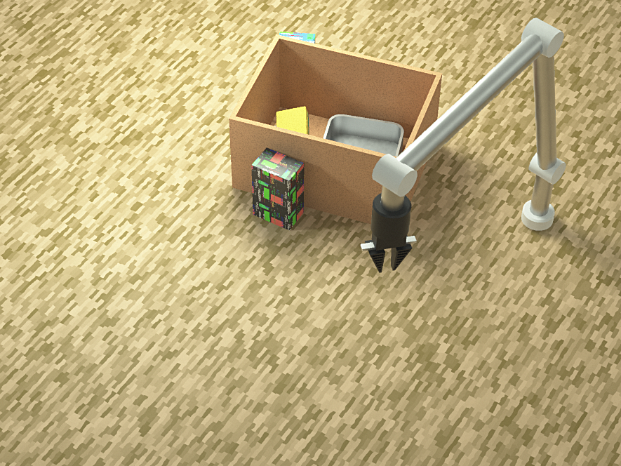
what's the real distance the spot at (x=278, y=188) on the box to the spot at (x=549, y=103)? 62 centimetres
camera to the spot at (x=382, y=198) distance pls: 245 centimetres
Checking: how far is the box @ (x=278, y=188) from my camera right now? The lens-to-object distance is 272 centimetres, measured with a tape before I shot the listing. 272 centimetres
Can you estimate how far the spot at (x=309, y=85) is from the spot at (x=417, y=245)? 45 centimetres
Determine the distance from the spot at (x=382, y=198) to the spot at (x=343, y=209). 58 centimetres
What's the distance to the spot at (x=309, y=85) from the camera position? 296 centimetres
